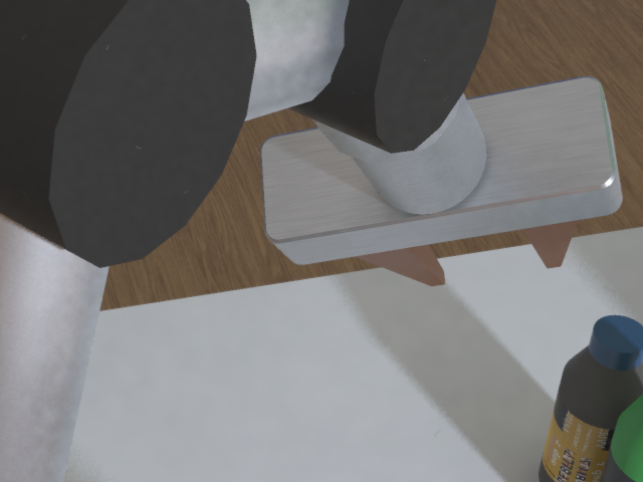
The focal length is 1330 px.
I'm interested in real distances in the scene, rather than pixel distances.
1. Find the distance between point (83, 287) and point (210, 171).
42 mm
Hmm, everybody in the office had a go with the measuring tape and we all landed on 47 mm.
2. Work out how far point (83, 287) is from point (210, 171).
47 mm
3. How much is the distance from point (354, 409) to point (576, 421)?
171 mm
